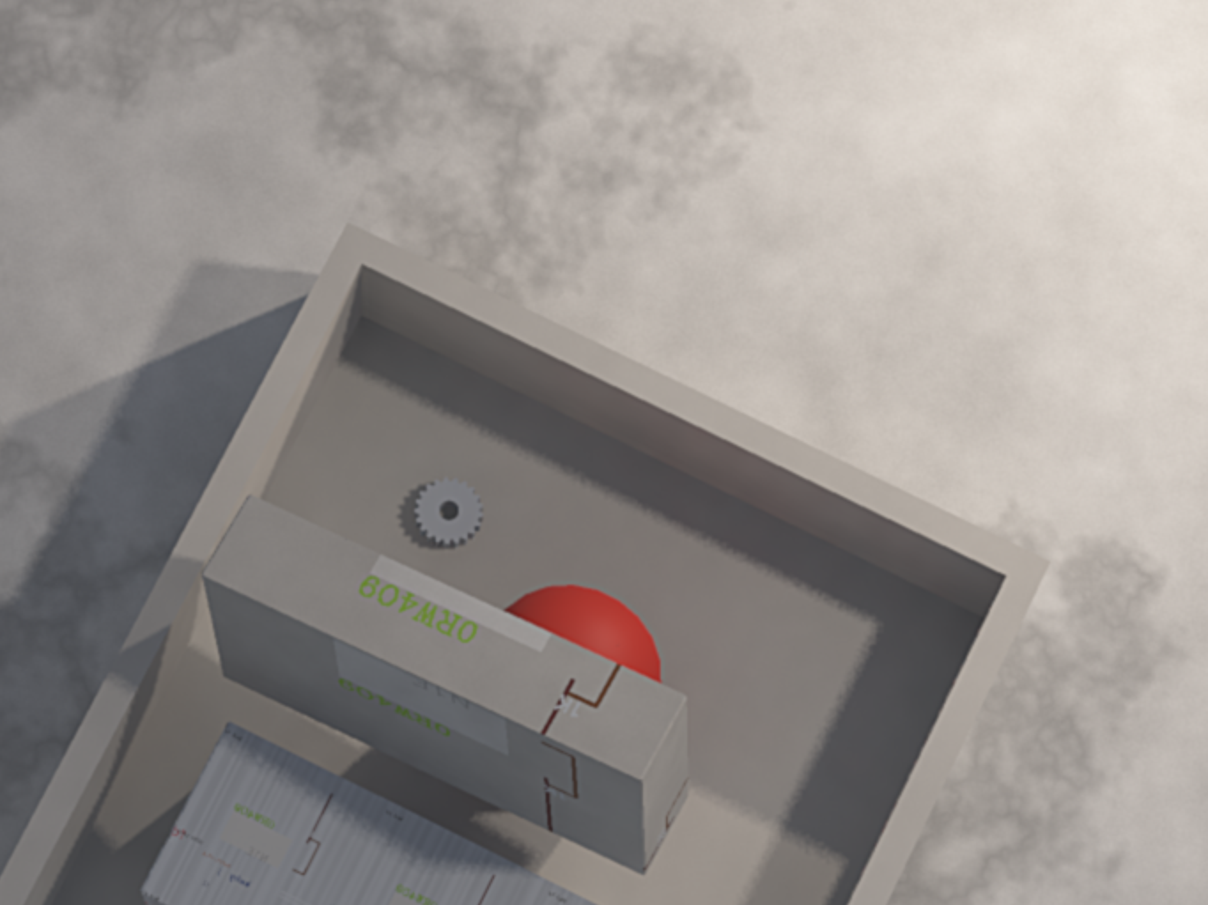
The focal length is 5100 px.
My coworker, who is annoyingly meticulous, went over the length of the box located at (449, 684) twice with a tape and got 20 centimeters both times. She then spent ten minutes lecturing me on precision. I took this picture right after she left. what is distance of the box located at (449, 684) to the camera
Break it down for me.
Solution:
Physical size ≈ 20.0 cm (your figure)
Edges: (206, 568), (687, 796)
Size in the image = √((687 − 206)² + (796 − 568)²) = 532 px
Depth = focal length × physical size / size in the image = 5100 × 20.0 / 532 = 191.7 cm
